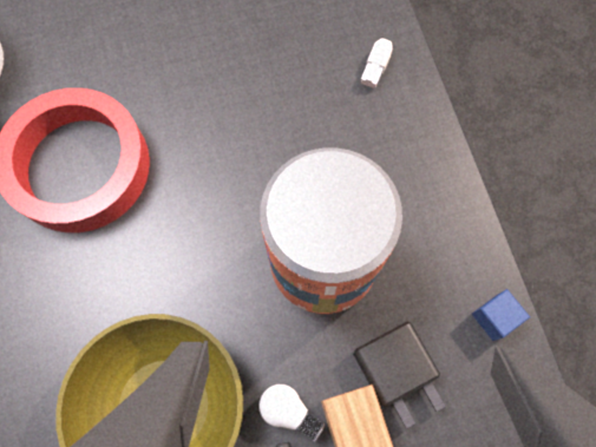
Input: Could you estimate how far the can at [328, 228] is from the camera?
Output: 28.6 cm.
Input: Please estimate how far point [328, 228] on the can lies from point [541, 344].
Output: 19 cm.
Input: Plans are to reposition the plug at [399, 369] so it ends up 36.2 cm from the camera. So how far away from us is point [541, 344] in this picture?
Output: 37.5 cm.
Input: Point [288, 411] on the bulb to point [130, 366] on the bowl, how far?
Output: 10.8 cm.
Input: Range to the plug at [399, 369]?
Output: 35.1 cm.
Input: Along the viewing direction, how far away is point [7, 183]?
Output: 38.7 cm.
